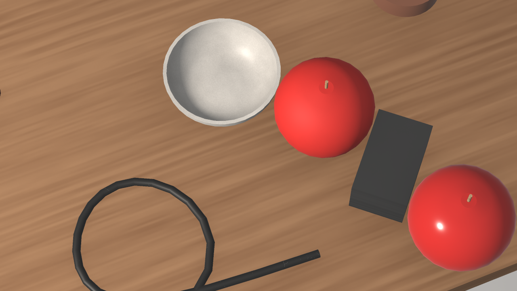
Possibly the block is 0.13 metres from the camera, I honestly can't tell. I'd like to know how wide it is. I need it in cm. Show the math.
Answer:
Depth ≈ 98.0 cm
Edges: (362, 156), (417, 174)
Apparent size = √((417 − 362)² + (174 − 156)²) = 58 px
Focal length ≈ 1240 px
True size = depth × apparent size ÷ focal length = 98.0 × 58 ÷ 1240 = 4.6 cm
